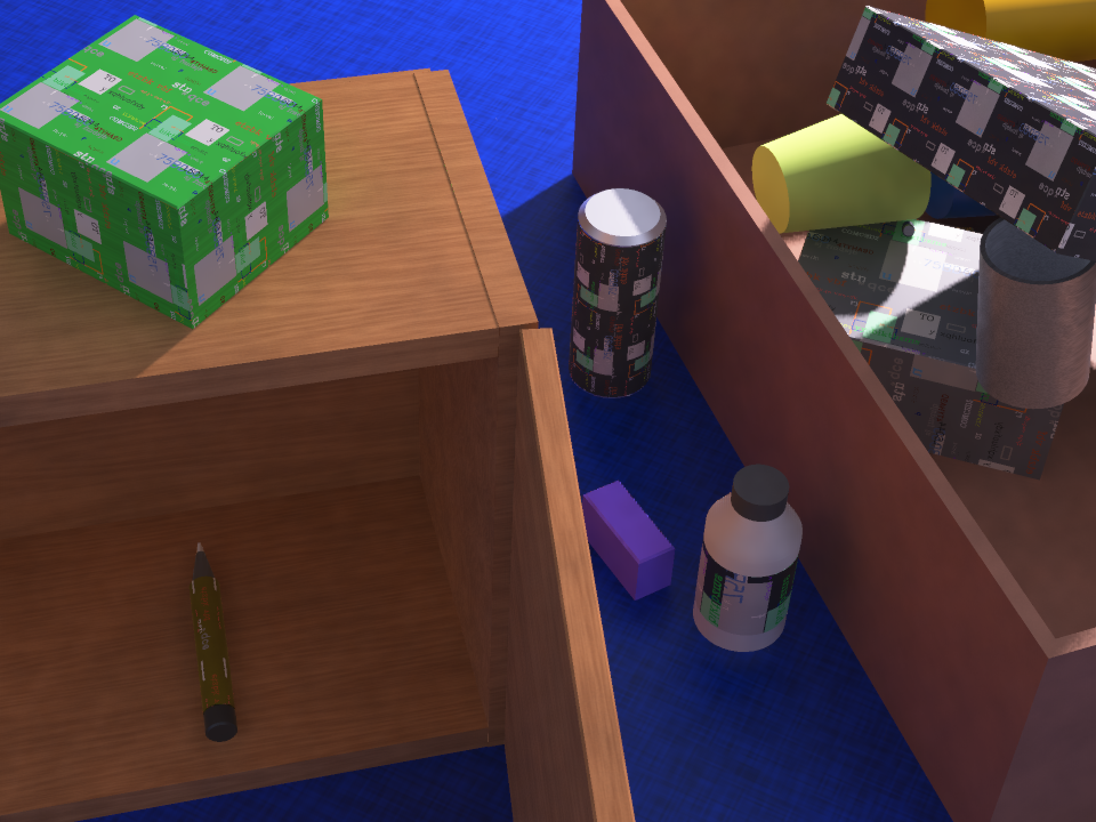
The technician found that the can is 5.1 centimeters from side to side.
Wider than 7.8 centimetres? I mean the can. No.
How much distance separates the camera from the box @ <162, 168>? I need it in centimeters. 78.2
